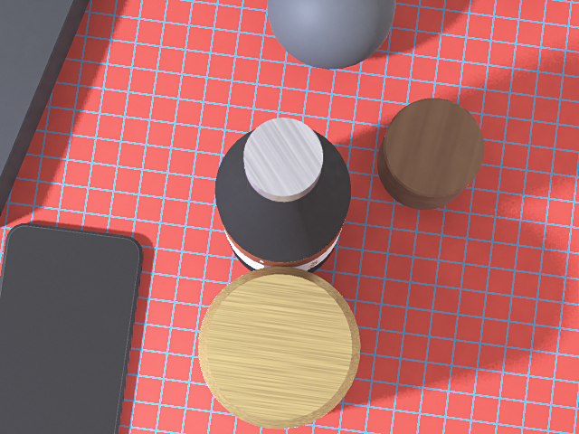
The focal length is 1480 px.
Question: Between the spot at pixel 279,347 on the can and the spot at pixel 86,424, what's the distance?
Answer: roughly 6 in

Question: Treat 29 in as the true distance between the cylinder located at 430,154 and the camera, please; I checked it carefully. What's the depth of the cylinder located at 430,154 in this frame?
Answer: 29 in

